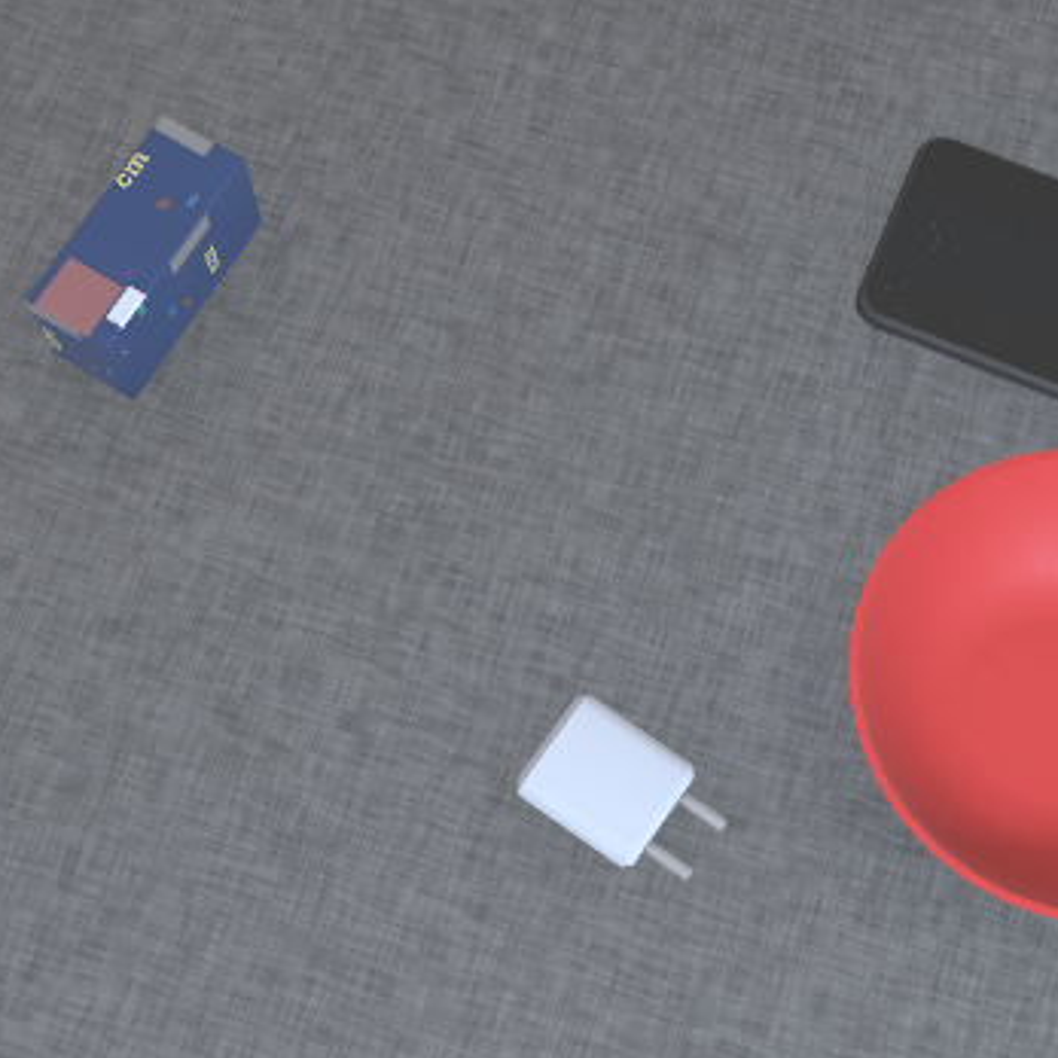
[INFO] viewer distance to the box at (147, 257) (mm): 531
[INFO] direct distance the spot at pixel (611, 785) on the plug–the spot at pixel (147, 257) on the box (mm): 222
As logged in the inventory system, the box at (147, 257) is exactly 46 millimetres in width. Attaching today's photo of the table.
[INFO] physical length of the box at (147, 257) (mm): 84
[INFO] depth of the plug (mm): 515
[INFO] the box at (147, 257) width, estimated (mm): 46
